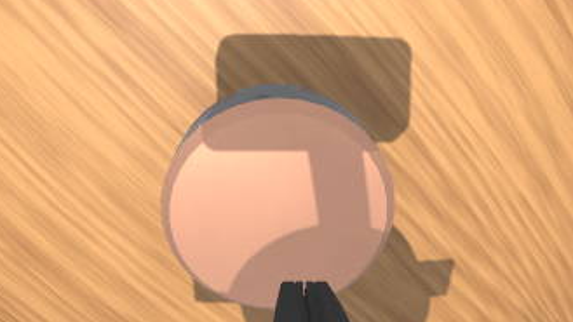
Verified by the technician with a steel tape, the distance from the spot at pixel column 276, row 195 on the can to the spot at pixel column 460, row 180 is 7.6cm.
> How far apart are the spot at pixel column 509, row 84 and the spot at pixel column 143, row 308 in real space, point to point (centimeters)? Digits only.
16.6
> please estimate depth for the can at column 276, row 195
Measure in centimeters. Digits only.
12.7
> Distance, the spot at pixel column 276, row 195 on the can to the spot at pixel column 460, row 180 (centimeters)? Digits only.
7.6
